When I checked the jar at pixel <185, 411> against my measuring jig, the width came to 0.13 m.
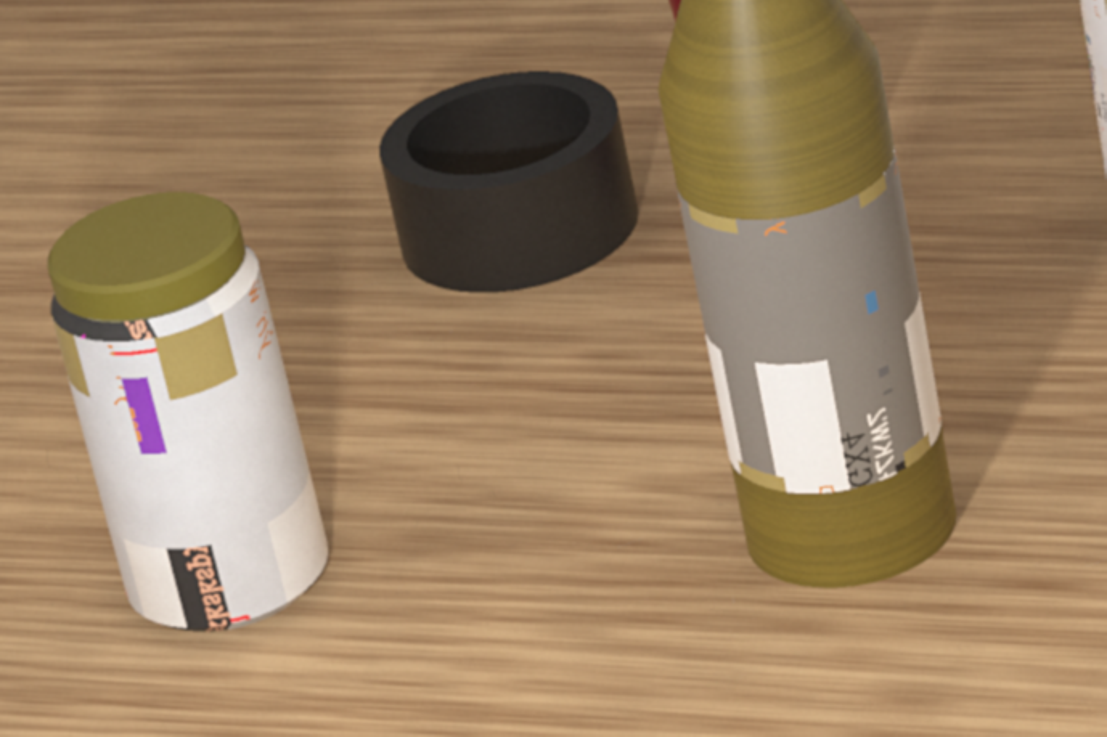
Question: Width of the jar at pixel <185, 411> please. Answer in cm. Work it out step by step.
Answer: Actual span = 13.0 cm, as given
There's nothing to calculate: the width is 13.0 cm.
